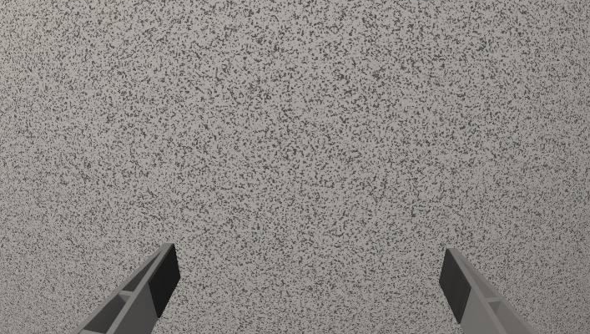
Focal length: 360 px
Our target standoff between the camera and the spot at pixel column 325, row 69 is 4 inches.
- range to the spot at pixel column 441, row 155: 10 inches
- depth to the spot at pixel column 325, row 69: 9 inches
